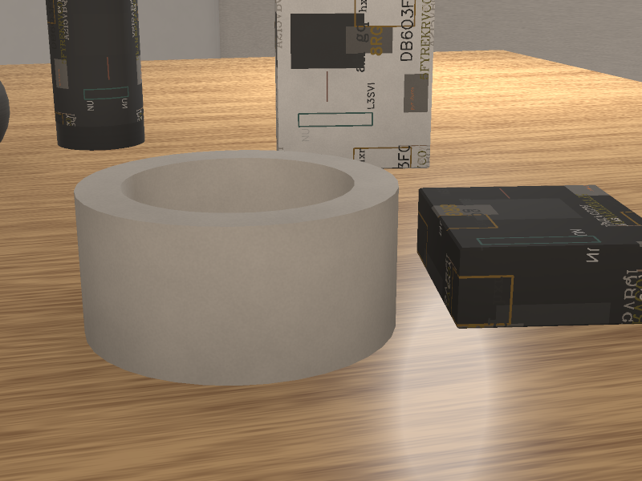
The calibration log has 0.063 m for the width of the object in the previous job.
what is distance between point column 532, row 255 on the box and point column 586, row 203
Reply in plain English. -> My estimate is 0.064 m.
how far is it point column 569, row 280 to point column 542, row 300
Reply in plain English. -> Looks like 0.011 m.
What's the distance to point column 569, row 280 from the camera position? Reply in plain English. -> Roughly 0.319 m.
